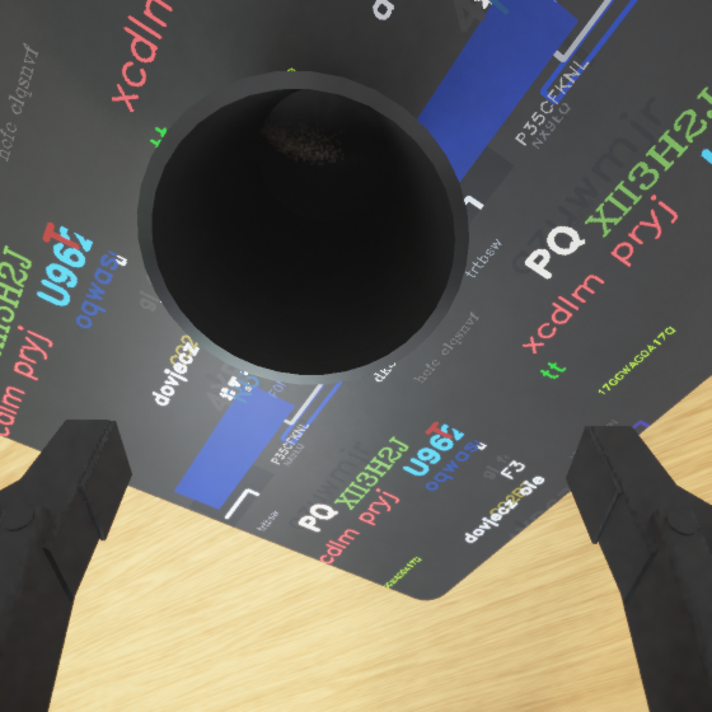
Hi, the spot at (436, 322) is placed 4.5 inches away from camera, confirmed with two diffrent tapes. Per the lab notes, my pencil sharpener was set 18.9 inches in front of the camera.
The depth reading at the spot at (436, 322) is 4.5 inches.
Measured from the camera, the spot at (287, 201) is 6.7 inches away.
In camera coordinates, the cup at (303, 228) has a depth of 6.7 inches.
